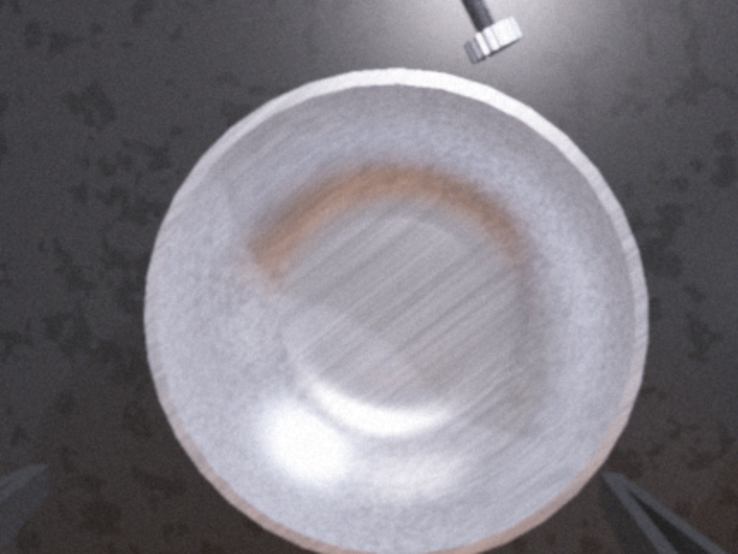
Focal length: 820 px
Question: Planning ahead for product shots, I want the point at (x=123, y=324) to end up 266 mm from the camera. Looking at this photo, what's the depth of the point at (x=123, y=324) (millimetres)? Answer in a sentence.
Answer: The point at (x=123, y=324) sits about 238 mm away.

